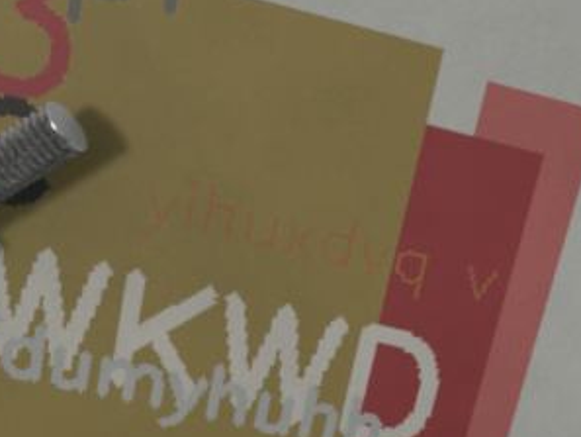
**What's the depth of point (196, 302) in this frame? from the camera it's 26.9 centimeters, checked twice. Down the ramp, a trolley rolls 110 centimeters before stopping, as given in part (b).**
26.9 centimeters.

